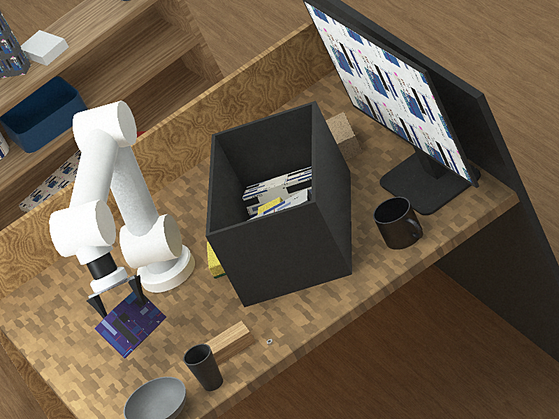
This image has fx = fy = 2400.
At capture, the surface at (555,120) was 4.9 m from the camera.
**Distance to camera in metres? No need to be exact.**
4.9 m from the camera.

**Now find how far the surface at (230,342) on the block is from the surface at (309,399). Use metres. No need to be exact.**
Straight line: 0.7 m.

